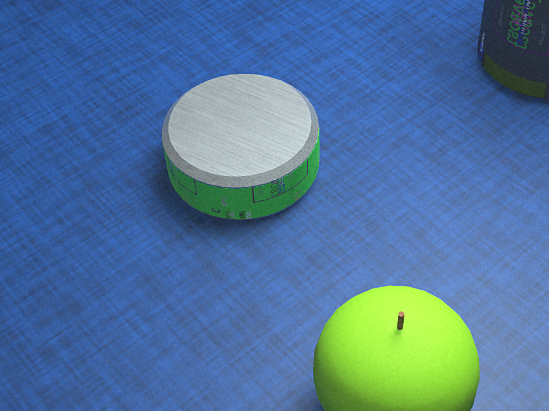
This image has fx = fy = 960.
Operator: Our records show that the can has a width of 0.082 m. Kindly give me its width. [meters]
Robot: 0.082 m
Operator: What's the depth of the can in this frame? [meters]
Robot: 0.503 m
